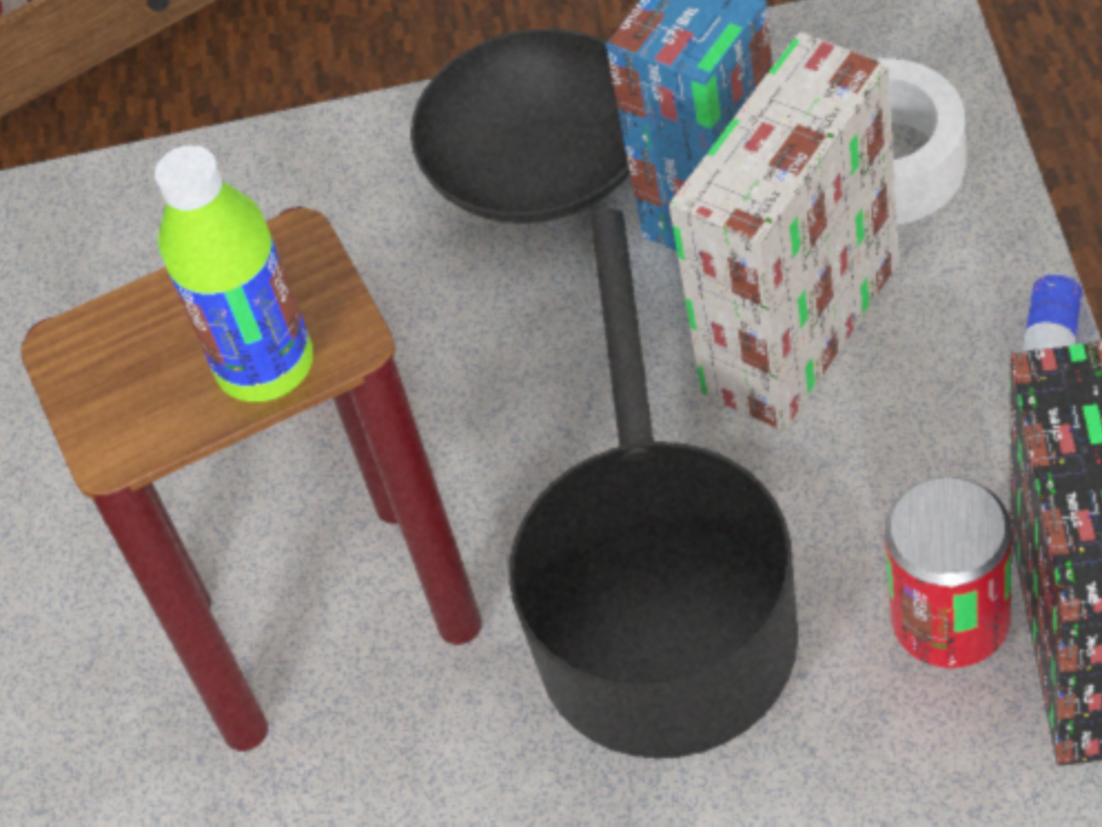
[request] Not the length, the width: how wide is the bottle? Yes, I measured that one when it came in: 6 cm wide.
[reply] 6 cm
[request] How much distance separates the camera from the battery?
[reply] 183 cm
